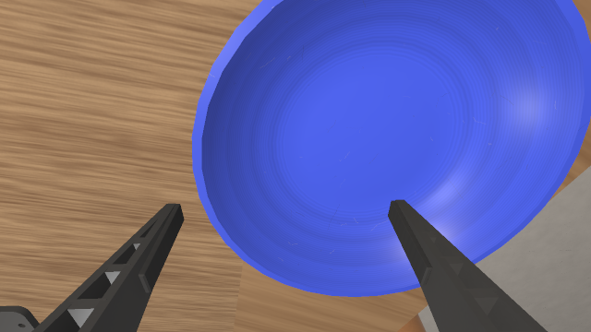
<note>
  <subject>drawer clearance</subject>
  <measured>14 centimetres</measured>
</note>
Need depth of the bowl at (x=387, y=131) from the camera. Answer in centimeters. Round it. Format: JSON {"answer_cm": 12}
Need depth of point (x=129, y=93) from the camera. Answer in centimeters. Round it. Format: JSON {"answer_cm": 11}
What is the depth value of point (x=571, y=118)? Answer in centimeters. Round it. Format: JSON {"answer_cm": 9}
